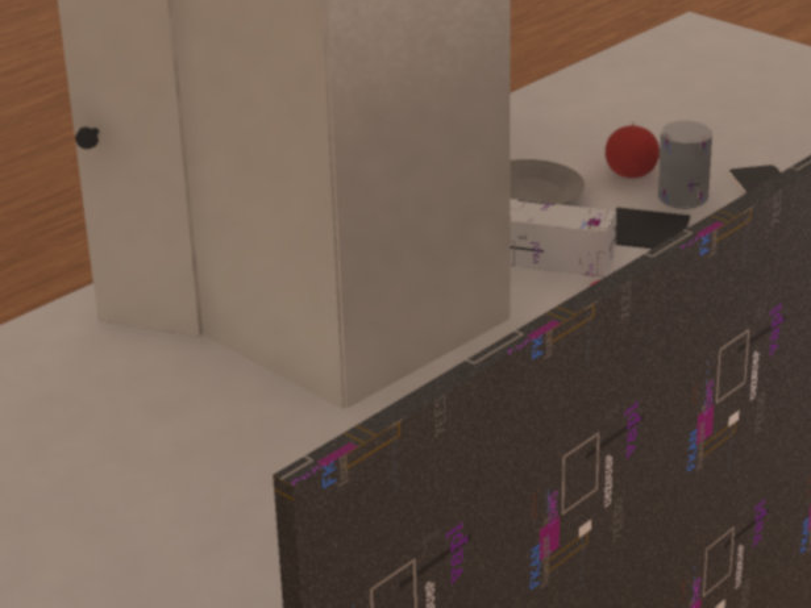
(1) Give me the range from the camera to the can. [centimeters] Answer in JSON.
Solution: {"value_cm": 257}
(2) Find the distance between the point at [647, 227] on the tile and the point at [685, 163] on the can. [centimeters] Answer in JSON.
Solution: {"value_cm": 11}
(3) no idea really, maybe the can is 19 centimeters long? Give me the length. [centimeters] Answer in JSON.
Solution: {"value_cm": 12}
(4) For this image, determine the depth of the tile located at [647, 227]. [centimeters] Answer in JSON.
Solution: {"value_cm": 255}
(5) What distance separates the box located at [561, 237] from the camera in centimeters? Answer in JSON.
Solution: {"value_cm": 241}
